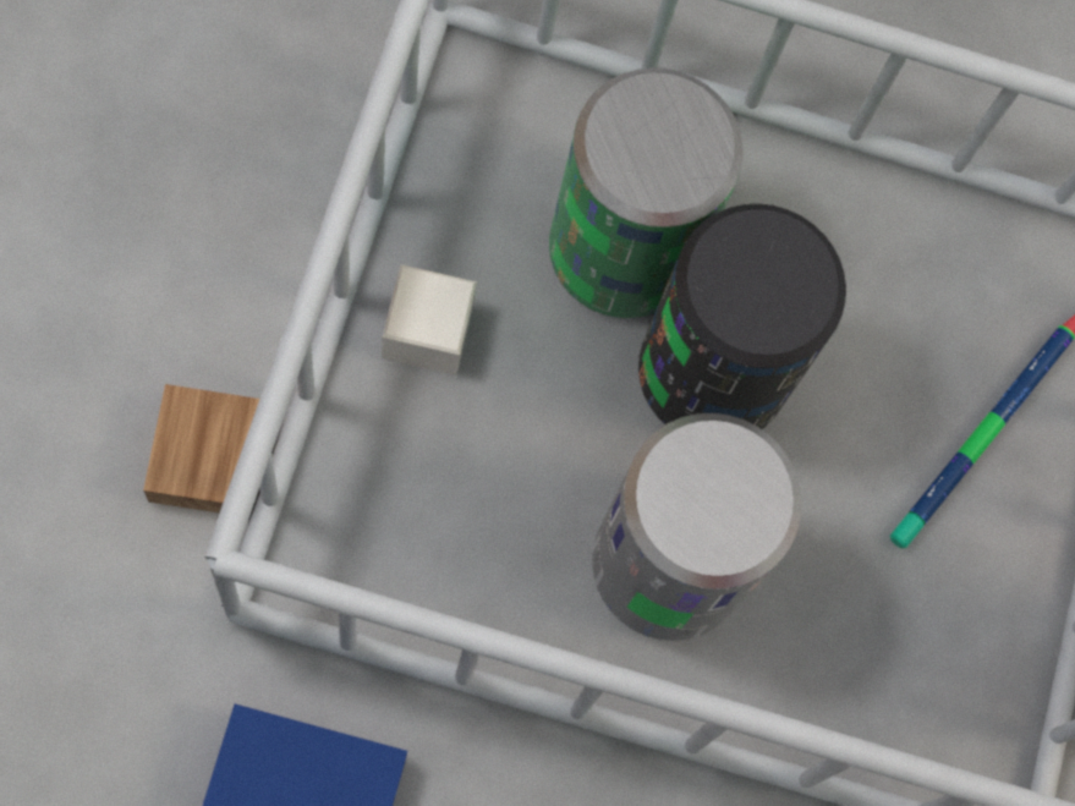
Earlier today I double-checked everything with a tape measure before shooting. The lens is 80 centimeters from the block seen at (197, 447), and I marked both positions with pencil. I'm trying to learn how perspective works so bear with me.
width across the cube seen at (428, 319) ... 3 centimeters
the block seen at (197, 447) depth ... 80 centimeters
